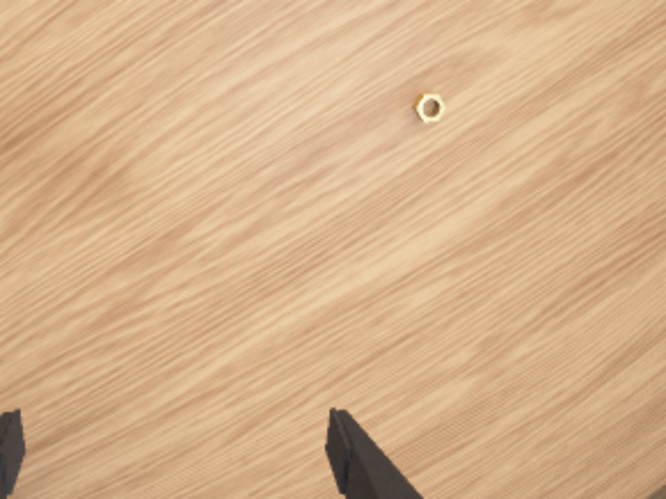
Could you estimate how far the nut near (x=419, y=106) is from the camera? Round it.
9 in from the camera.
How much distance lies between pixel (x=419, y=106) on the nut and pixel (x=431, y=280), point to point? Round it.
Around 3 in.
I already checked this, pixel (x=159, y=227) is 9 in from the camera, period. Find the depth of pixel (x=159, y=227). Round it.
It's 9 in.
